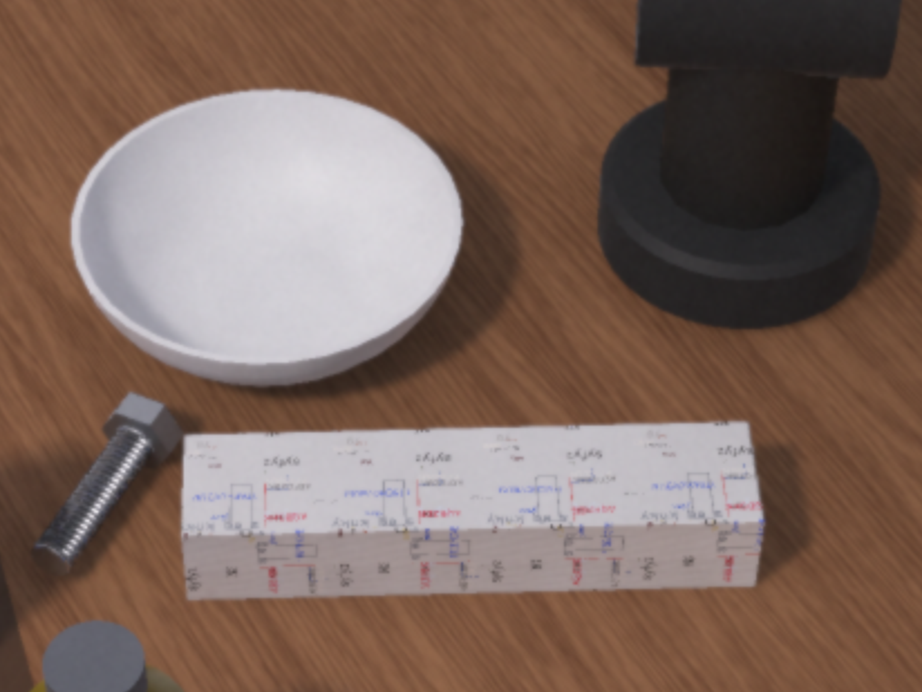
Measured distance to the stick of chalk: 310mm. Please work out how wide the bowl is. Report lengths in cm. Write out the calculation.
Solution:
Distance from the camera: about 102.7 cm
Endpoints: (72, 237), (459, 237)
Span in pixels = 459 - 72 = 387 px
Focal length: about 2710 px
Actual span = distance from the camera * span in pixels / focal length = 102.7 * 387 / 2710 = 14.7 cm
